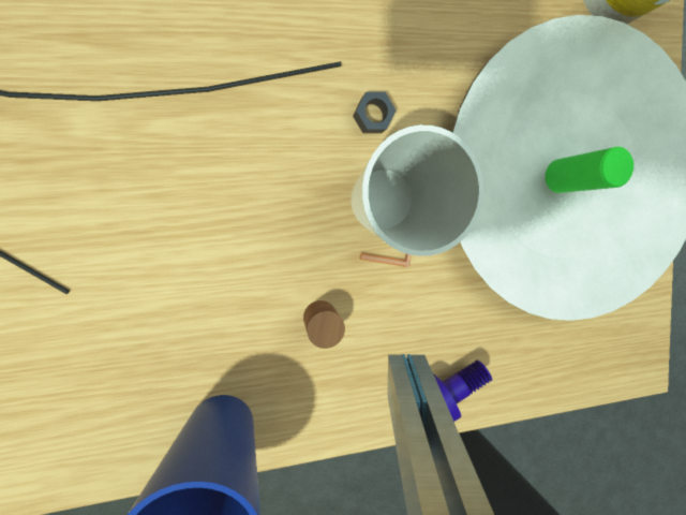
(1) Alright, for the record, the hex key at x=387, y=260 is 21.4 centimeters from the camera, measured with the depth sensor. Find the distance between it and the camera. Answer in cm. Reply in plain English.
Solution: It's 21.4 centimeters away.
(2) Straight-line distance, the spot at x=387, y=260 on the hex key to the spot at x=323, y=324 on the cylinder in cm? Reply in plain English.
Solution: 5.7 centimeters
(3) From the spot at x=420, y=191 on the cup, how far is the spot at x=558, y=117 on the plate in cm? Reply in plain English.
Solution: Straight line: 10.9 centimeters.
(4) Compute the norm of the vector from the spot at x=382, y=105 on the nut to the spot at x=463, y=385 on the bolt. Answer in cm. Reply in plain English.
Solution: It comes to 17.1 centimeters.
